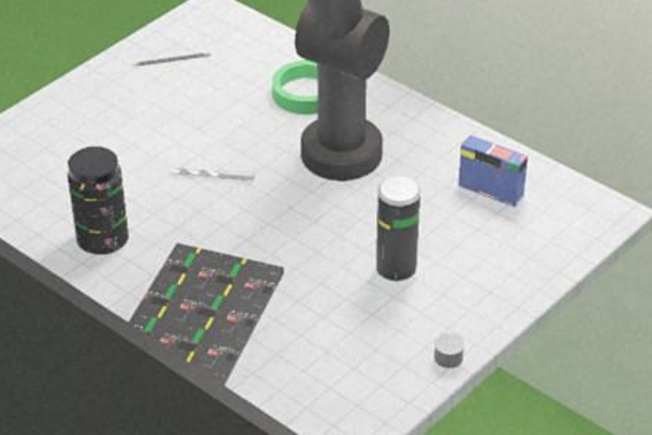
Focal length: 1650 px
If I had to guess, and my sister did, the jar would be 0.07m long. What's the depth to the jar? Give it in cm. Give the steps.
Physical span ≈ 13.9 cm
Opposite edges: (91, 147), (103, 253)
Span in the image = √((103 - 91)² + (253 - 147)²) = 107 px
Depth = focal length × physical span / span in the image = 1650 × 13.9 / 107 = 214.3 cm
